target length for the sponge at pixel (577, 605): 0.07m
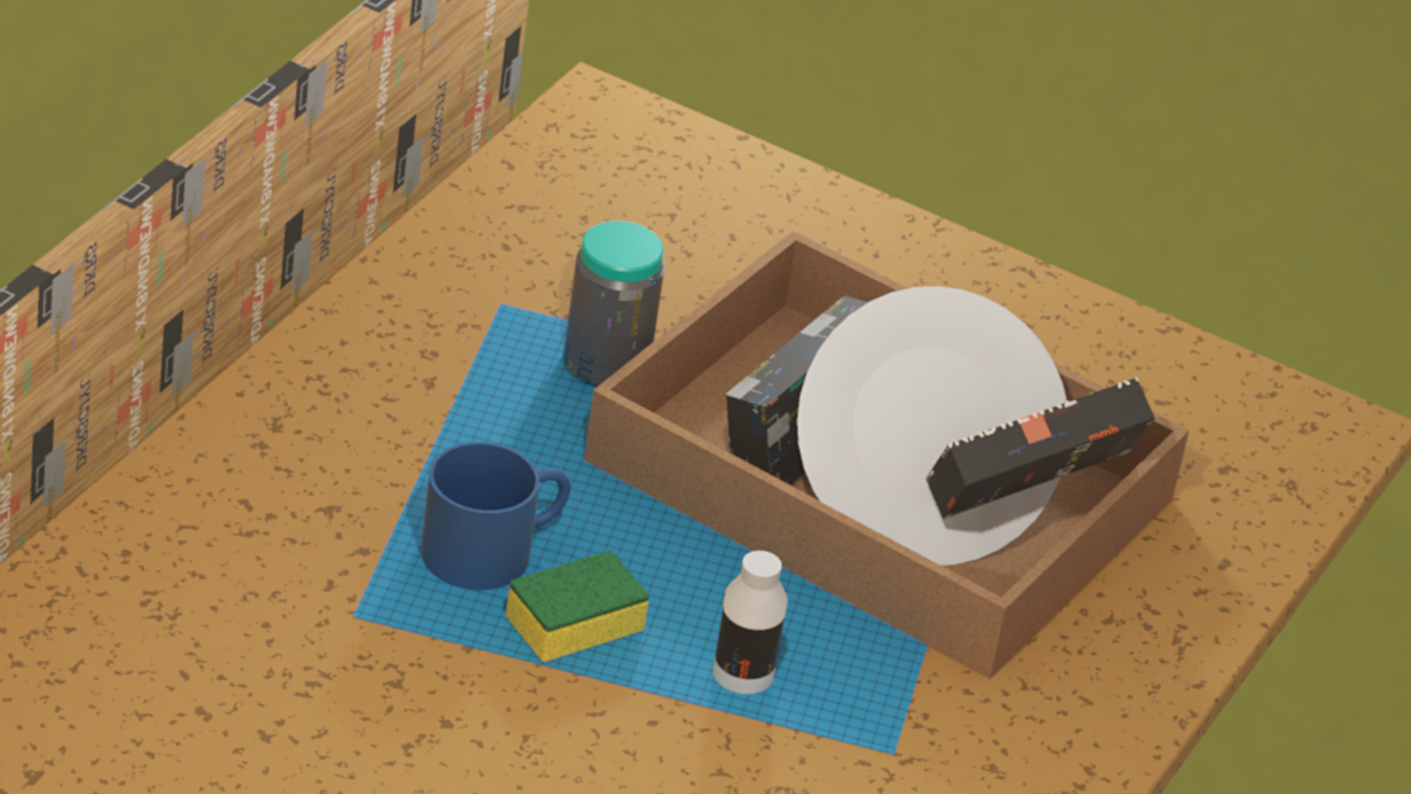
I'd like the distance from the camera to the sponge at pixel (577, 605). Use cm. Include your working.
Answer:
Real span ≈ 10.5 cm
Opposite edges: (514, 625), (641, 585)
Span in the image = √((641 − 514)² + (625 − 585)²) = 133 px
Focal length ≈ 4470 px
Distance from the camera = focal length × real span ÷ span in the image = 4470 × 10.5 ÷ 133 = 352.9 cm
